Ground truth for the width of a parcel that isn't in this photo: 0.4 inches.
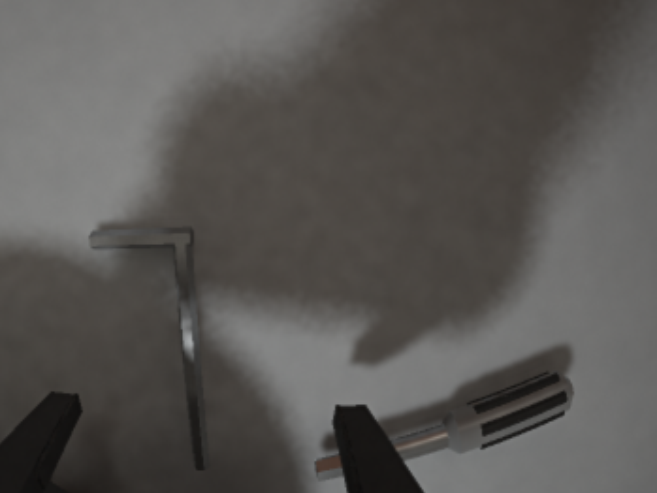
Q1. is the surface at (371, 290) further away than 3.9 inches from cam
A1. yes

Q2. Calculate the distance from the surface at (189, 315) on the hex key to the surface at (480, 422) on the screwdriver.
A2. around 3.6 inches

